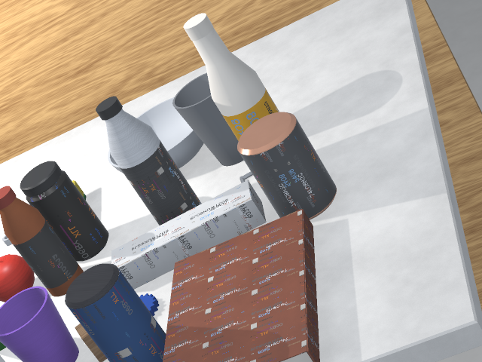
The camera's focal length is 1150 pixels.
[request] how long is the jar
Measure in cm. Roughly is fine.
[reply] 14
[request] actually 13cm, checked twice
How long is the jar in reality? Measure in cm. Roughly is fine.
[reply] 13
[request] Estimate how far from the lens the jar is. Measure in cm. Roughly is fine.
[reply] 139
